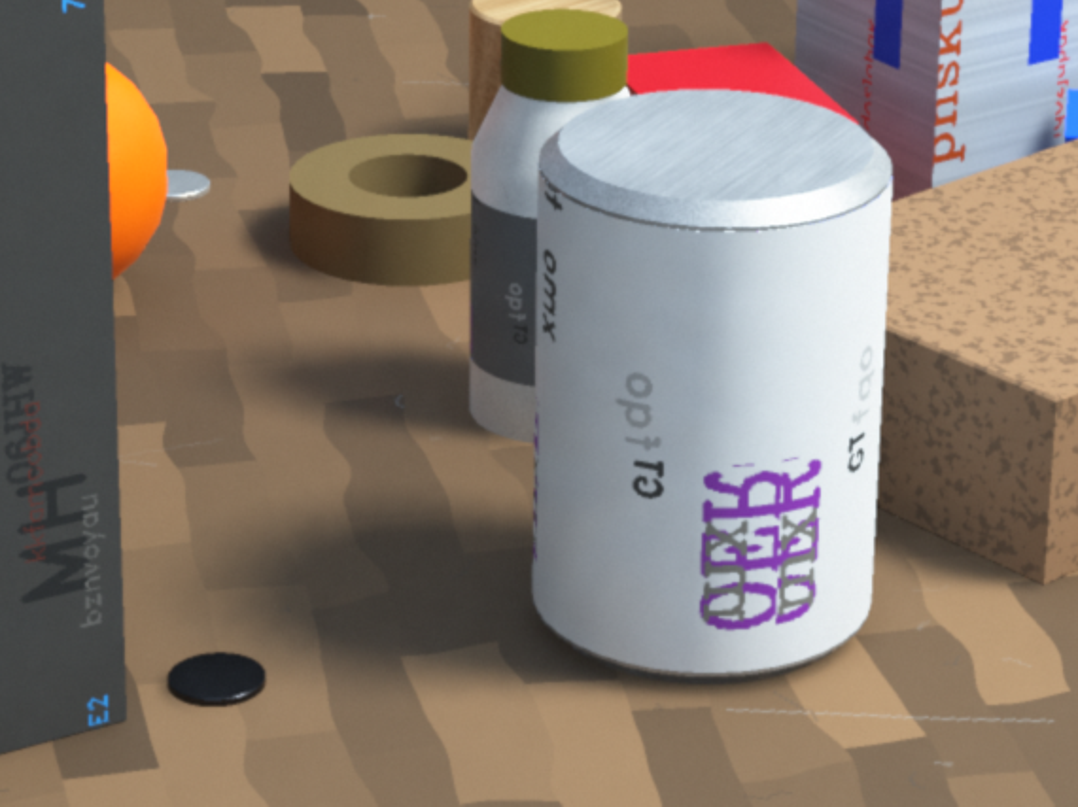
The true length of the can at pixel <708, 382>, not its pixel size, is 0.126 meters.
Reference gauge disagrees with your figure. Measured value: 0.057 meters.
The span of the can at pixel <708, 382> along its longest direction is 0.057 meters.
